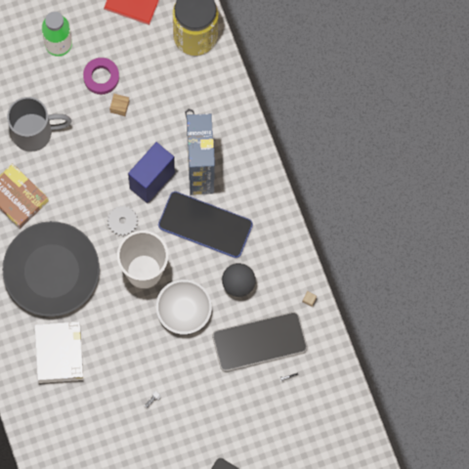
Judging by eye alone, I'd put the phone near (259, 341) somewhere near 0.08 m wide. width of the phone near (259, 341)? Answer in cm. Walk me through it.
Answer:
Depth ~ 362.3 cm
Endpoints: (254, 320), (264, 361)
Apparent span = sqrt((264 - 254)**2 + (361 - 320)**2) = 42 px
Focal length ~ 2210 px
Real span = depth * apparent span / focal length = 362.3 * 42 / 2210 = 6.9 cm
